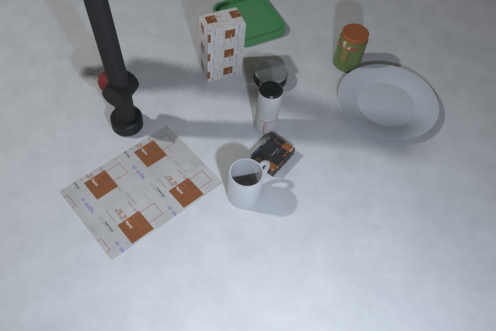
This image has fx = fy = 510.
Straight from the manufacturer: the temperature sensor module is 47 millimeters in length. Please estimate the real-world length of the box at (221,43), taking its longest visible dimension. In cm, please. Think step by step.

Distance from the camera ≈ 126.2 cm
Opposite edges: (222, 10), (222, 78)
Size in pixels = 78 - 10 = 68 px
True size = distance from the camera * size in pixels / focal length = 126.2 * 68 / 510 = 16.8 cm
